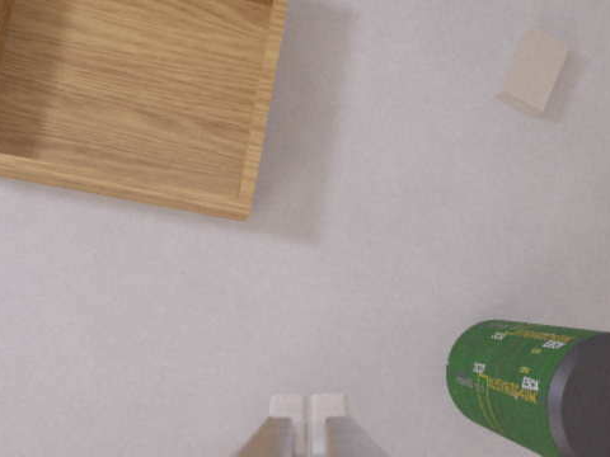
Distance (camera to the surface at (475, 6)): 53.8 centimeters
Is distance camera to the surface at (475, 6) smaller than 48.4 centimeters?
no

